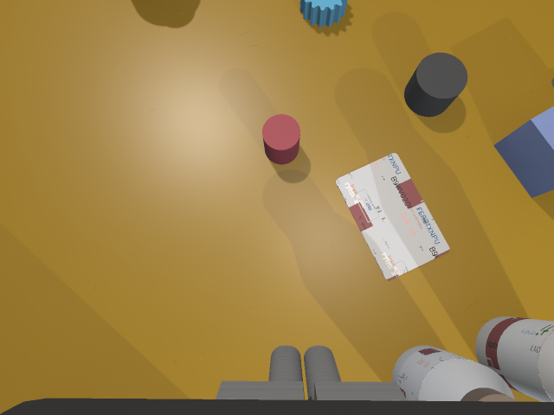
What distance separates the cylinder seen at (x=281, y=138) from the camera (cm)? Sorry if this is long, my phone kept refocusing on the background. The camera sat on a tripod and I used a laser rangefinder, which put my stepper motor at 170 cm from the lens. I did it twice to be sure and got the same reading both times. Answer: Approximately 28.7 cm
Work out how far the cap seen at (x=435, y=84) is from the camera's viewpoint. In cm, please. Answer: Approximately 29.5 cm
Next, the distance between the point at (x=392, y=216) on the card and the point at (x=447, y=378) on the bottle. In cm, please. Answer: Approximately 12.5 cm
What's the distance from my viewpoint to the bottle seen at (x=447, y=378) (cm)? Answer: Approximately 21.5 cm
